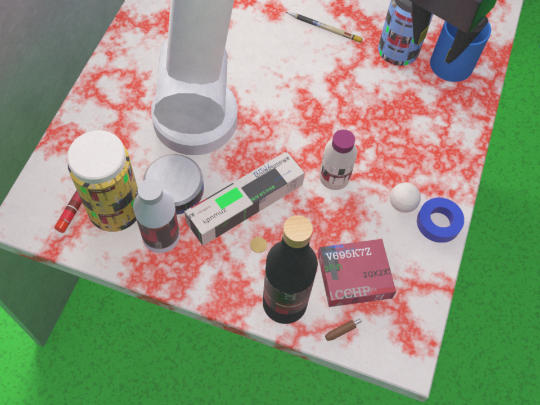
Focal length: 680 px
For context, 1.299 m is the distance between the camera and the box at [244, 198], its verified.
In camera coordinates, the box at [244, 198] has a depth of 1.299 m.
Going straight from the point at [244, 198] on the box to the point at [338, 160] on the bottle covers 0.193 m.
